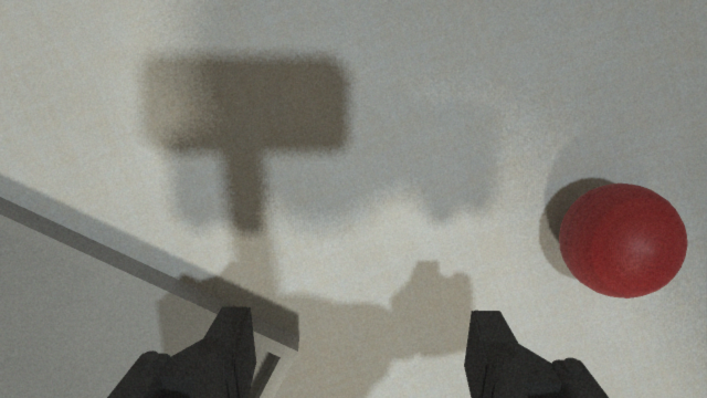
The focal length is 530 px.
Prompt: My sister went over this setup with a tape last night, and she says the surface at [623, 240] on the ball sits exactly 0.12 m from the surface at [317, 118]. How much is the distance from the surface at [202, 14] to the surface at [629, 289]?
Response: 0.19 m

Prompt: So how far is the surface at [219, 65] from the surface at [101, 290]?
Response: 0.1 m

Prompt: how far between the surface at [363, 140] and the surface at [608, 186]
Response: I get 0.09 m.

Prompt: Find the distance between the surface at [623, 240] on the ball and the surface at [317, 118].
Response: 0.12 m

